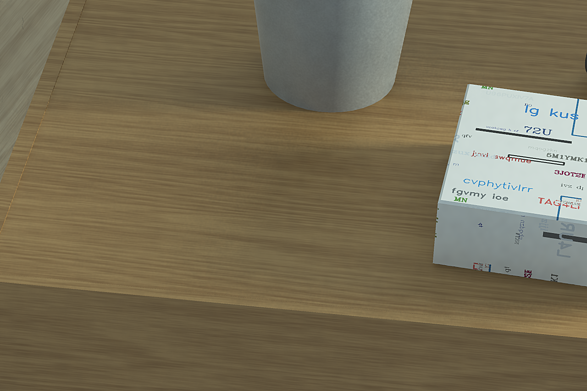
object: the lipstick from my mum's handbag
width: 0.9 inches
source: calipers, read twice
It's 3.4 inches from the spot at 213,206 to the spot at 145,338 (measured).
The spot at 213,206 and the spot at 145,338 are 3.4 inches apart.
